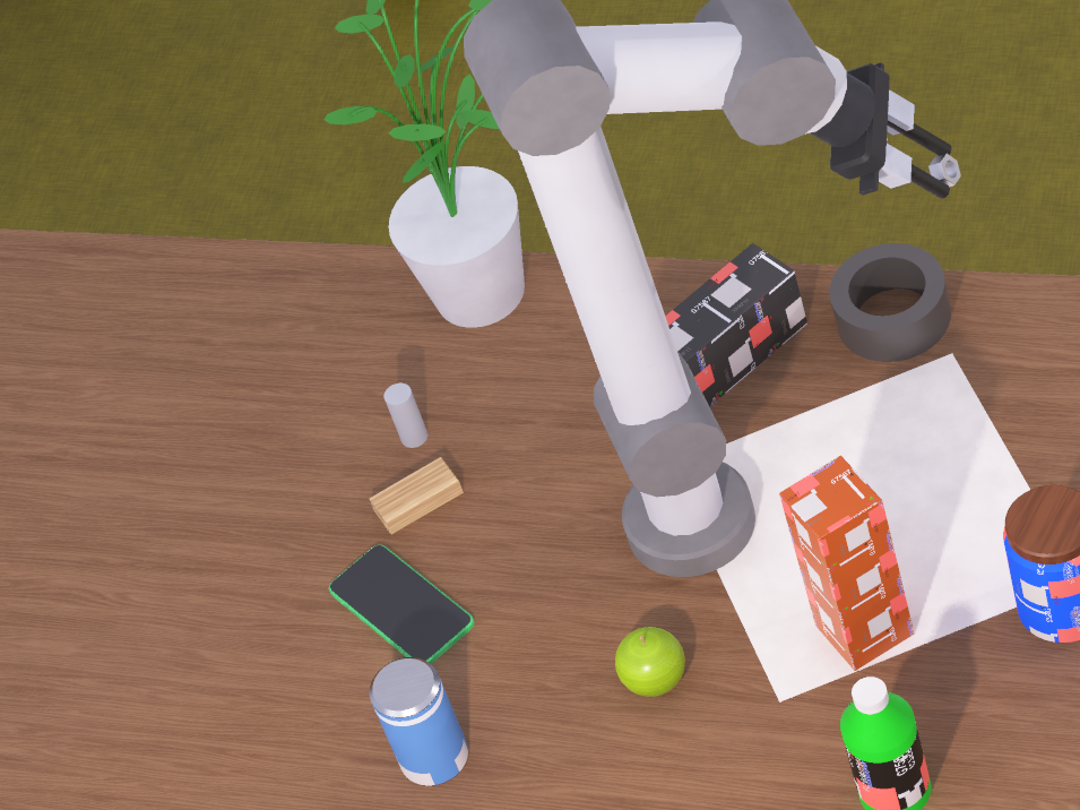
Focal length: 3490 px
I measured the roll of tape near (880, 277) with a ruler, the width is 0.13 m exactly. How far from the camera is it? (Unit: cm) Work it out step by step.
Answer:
Actual size = 13.0 cm (as stated)
Edge pixels: (834, 313), (947, 291)
Apparent size = sqrt((947 - 834)**2 + (313 - 291)**2) = 115 px
Distance from the camera = focal length * actual size / apparent size = 3490 * 13.0 / 115 = 394.5 cm
